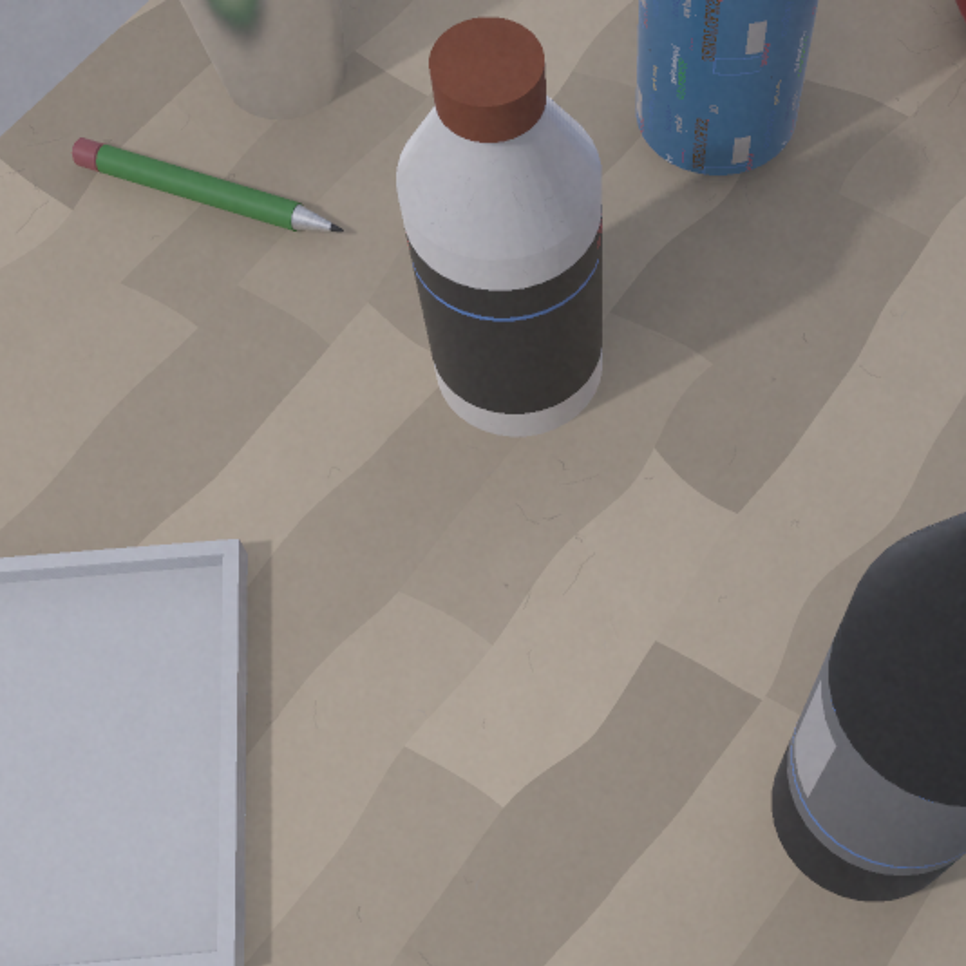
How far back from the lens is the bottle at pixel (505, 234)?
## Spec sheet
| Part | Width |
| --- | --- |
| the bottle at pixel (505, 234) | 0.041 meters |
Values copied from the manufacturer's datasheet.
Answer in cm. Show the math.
Physical size ≈ 4.1 cm, as given
Endpoints: (404, 226), (601, 226)
Size in the image = 601 − 404 = 197 px
Focal length ≈ 1340 px
Distance from the camera = focal length × physical size / size in the image = 1340 × 4.1 / 197 = 27.9 cm
